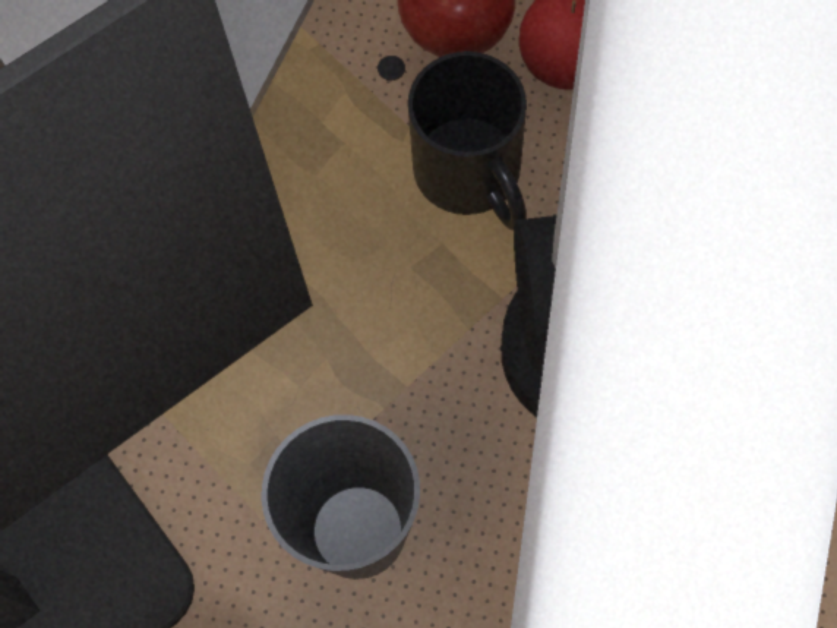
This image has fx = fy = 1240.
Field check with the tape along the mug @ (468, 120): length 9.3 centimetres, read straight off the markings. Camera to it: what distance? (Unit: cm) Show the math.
Physical span ~ 9.3 cm (as stated)
Opposite edges: (467, 51), (467, 214)
Span in the image = 214 - 51 = 163 px
Distance from the camera = focal length * physical span / span in the image = 1240 * 9.3 / 163 = 70.7 cm
